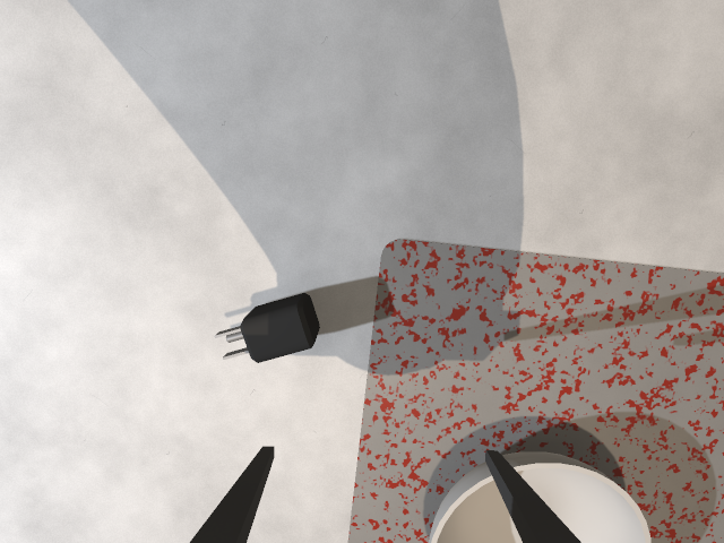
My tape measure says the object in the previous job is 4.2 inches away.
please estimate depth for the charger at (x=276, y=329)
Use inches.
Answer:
8
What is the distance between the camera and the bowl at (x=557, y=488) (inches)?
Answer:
9.9
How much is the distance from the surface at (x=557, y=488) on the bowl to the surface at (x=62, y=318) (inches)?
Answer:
12.5
